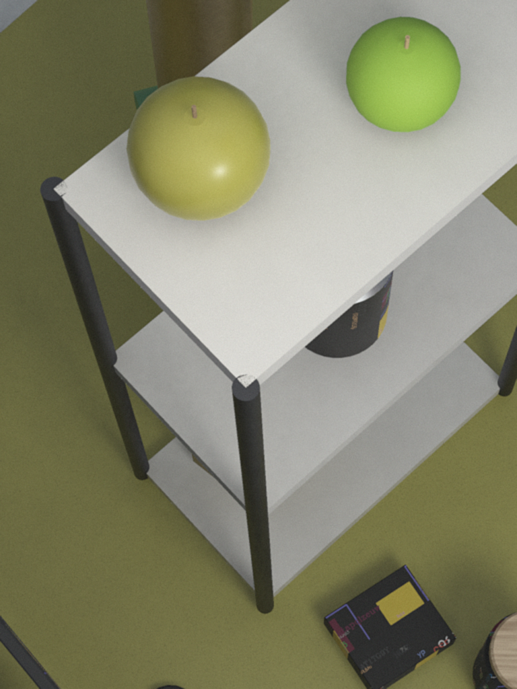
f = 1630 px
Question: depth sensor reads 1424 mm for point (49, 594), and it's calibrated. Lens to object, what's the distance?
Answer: The answer is 1424 mm.

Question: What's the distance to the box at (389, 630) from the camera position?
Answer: The camera is 1376 mm from the box at (389, 630).

